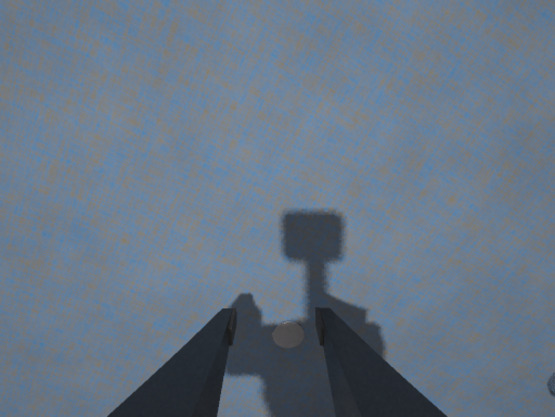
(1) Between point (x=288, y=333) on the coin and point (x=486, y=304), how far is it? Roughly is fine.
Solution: About 0.15m
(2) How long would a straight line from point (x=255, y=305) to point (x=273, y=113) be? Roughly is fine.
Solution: About 0.13m
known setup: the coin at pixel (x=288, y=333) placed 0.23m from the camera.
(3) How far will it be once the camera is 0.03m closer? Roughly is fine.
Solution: 0.2m
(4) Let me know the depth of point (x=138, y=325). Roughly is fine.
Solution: About 0.22m
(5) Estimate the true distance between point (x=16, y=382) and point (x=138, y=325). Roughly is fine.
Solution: About 0.11m
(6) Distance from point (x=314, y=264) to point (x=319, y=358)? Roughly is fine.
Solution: About 0.09m
